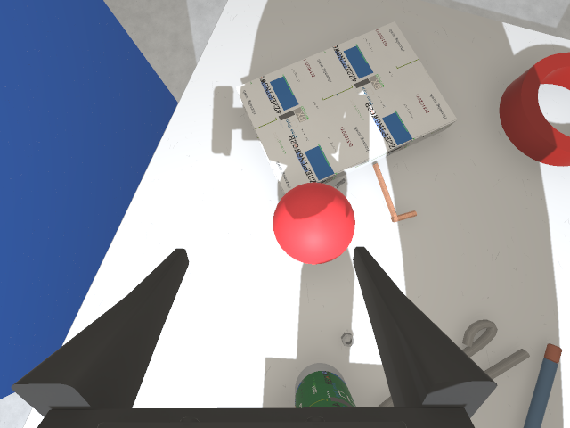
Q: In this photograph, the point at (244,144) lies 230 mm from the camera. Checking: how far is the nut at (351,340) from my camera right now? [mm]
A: roughly 195 mm
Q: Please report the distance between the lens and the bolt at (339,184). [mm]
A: roughly 217 mm
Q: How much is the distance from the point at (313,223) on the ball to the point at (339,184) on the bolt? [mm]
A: roughly 77 mm
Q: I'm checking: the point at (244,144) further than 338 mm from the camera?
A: no
